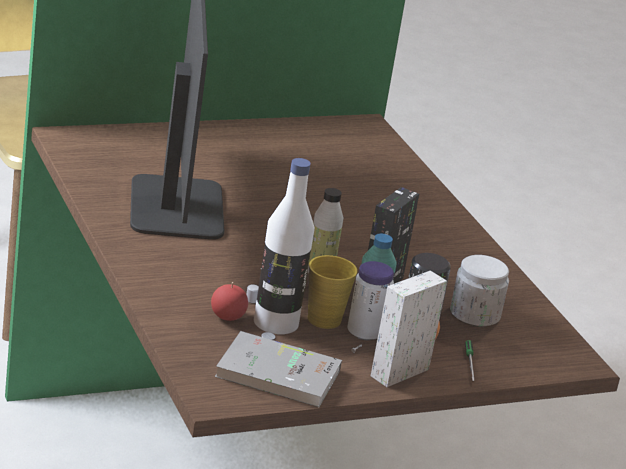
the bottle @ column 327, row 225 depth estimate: 3.12 m
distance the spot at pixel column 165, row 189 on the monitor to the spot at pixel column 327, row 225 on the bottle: 0.34 m
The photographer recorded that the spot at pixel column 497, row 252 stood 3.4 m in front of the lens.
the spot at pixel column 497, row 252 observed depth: 3.4 m
